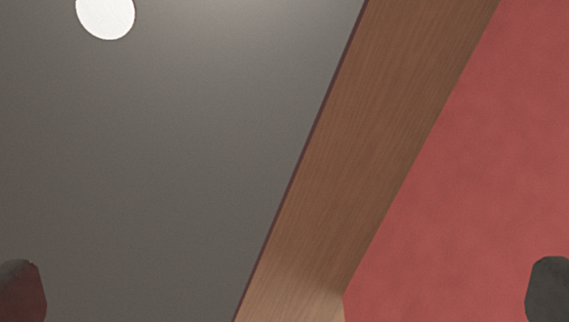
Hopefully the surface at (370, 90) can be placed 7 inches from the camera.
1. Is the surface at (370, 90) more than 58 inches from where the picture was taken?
nope
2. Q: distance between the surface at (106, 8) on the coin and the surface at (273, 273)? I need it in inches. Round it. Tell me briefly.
They're about 41 inches apart.
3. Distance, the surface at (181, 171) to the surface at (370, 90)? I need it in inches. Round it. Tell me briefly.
Around 32 inches.
